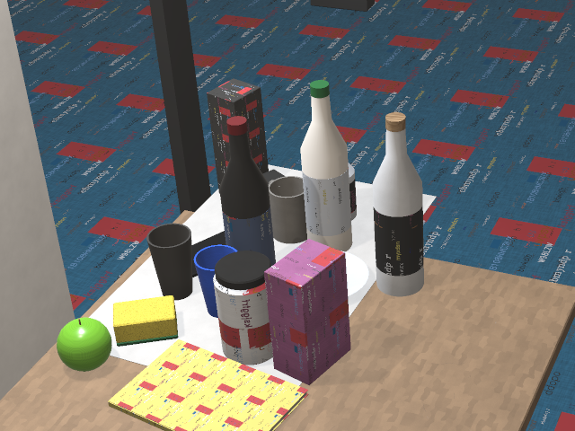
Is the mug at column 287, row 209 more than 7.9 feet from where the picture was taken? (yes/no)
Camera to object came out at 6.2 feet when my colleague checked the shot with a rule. No.
